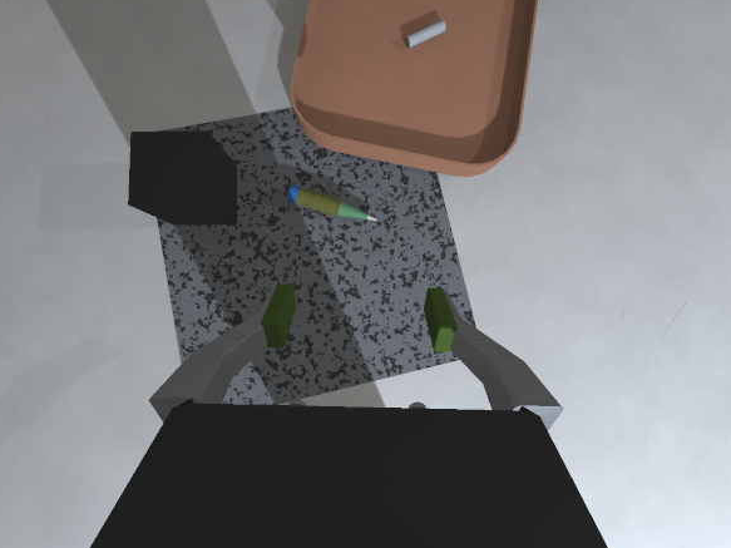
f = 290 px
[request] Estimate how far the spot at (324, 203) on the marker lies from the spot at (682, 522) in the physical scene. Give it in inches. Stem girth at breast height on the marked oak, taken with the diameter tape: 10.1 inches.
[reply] 17.9 inches
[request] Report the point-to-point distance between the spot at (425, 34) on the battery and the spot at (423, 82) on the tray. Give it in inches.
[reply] 1.8 inches
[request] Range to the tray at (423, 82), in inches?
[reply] 11.8 inches
